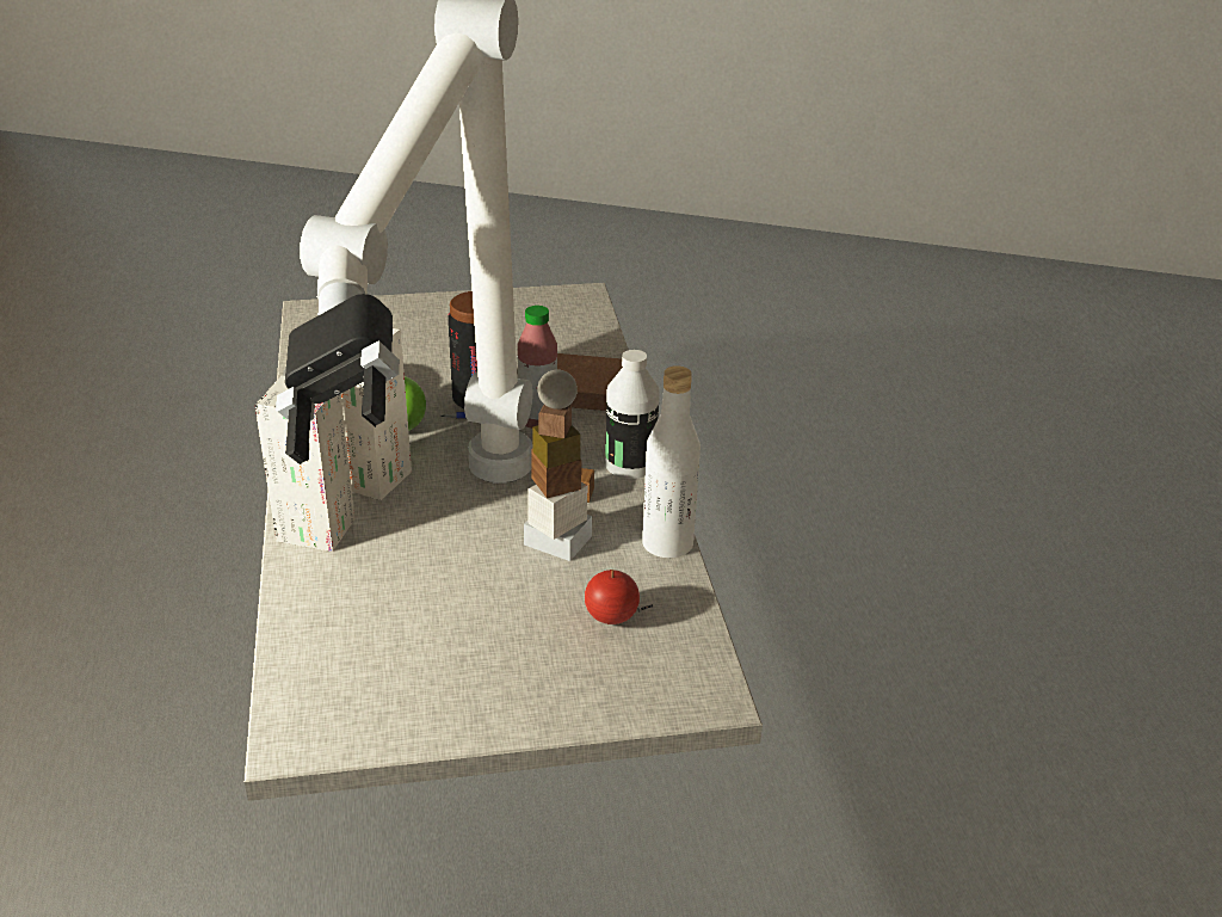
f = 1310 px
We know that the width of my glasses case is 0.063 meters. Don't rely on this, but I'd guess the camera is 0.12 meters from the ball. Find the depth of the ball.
1.39 meters

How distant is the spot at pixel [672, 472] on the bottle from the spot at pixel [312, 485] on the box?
0.4 meters

